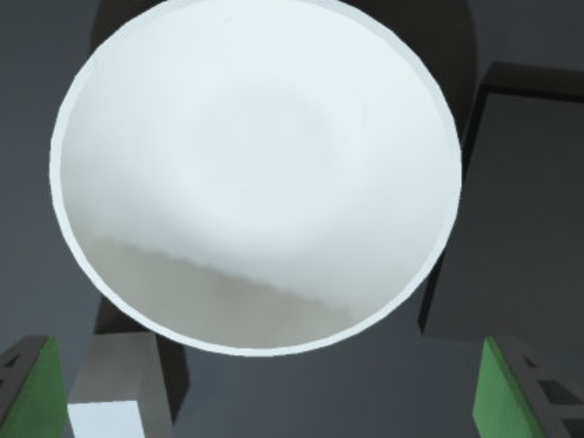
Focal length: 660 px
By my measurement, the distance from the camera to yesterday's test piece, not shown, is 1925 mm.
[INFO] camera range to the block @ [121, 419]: 226 mm
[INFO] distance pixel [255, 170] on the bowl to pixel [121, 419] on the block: 97 mm
